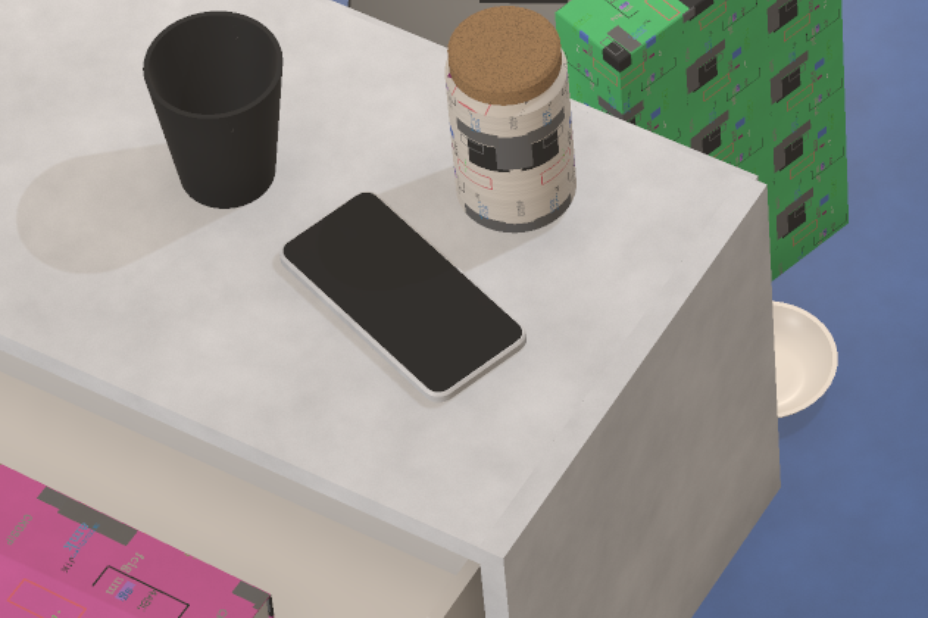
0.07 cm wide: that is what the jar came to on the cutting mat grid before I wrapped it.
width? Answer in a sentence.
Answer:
That 0.07 cm doesn't fit this picture. I'd estimate 0.07 metres.
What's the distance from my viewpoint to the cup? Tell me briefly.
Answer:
Maybe 4 metres.
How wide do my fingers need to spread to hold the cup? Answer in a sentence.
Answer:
I'd estimate 0.07 metres.
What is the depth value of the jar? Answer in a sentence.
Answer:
I'd estimate 3.87 metres.
